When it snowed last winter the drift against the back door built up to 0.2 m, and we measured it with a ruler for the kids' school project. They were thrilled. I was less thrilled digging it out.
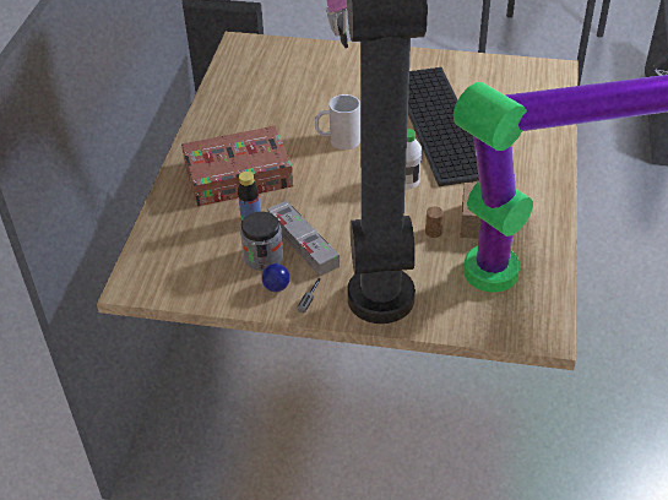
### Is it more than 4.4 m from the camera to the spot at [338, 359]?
No

